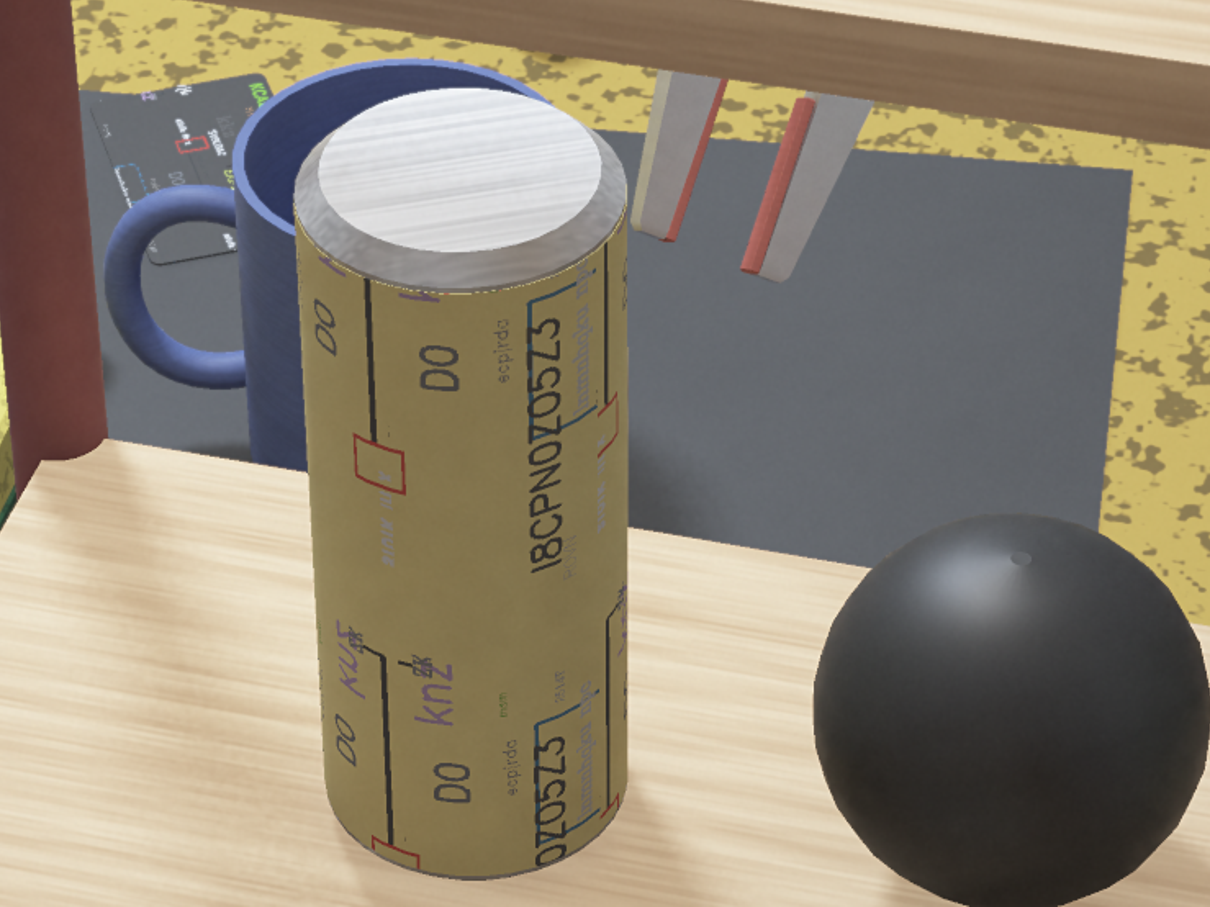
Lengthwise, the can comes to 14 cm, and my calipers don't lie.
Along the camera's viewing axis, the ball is 78.6 cm out.
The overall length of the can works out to 14 cm.
